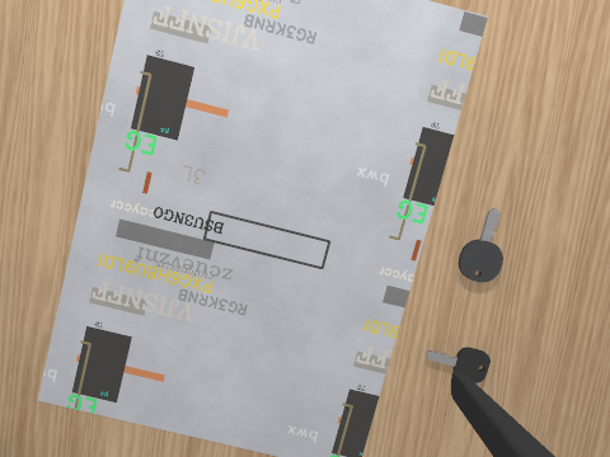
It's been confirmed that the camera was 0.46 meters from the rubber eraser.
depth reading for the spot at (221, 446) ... 0.38 meters
